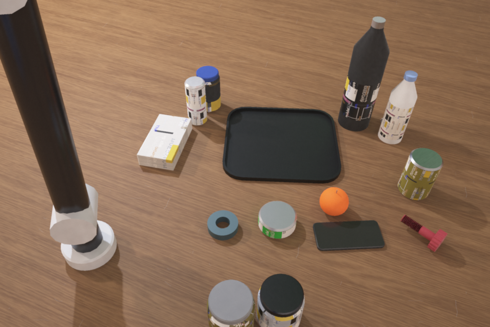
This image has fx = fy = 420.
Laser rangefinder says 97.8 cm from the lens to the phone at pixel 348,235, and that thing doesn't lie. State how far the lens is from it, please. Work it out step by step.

Distance from the camera ~ 97.8 cm (your figure)
There's nothing to calculate: the depth is 97.8 cm.
